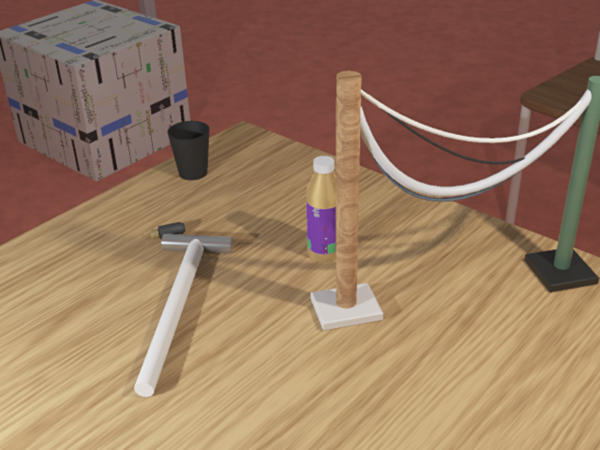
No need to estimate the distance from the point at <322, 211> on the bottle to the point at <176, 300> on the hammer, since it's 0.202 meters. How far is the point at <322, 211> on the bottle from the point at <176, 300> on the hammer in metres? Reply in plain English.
According to the information above, 0.202 meters.

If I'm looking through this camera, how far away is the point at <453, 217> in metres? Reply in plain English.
1.089 meters.

